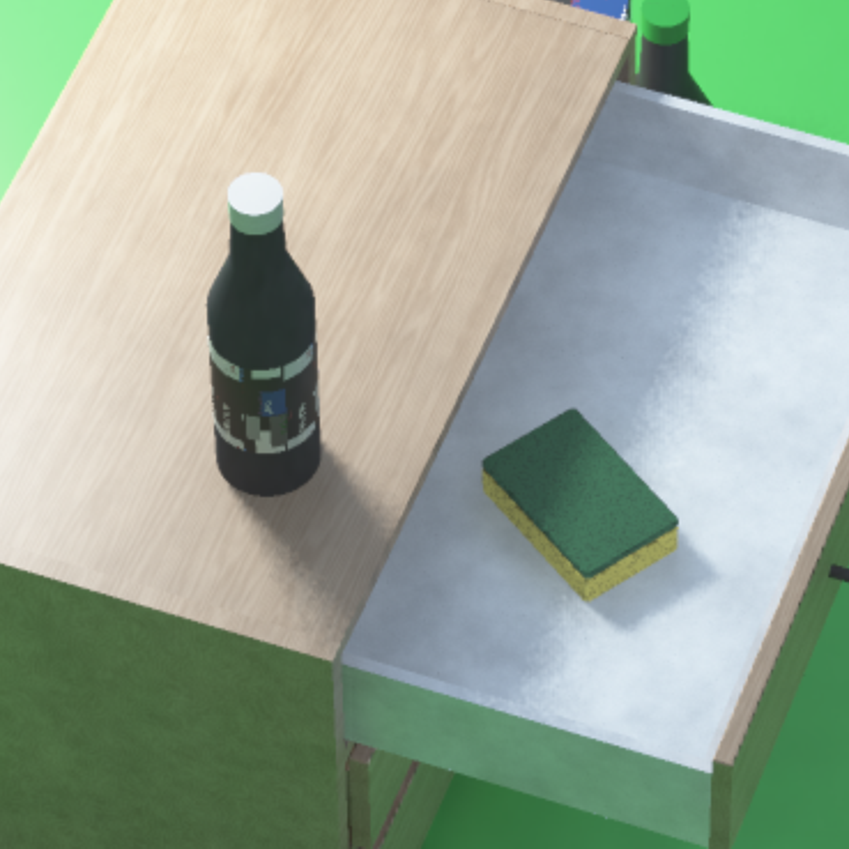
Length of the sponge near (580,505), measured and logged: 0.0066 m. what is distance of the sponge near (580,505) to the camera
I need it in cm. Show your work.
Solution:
0.0066 m can't be right, so I'll go by the picture.
Physical size ≈ 10.9 cm
Opposite edges: (520, 438), (639, 569)
Apparent size = √((639 - 520)² + (569 - 438)²) = 177 px
Focal length ≈ 6180 px
Depth = focal length · physical size / apparent size = 6180 · 10.9 / 177 = 380.6 cm
